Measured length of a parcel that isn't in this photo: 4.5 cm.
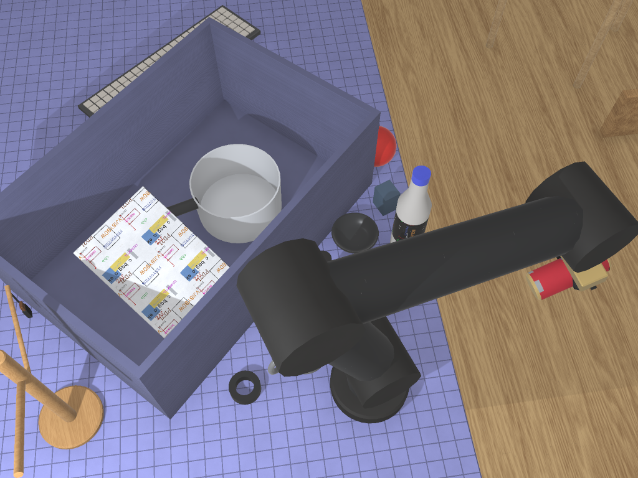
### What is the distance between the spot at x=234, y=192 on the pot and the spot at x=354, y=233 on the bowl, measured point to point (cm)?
roughly 25.7 cm

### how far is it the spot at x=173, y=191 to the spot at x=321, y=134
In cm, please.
roughly 32 cm

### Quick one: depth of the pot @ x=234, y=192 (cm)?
roughly 131.5 cm

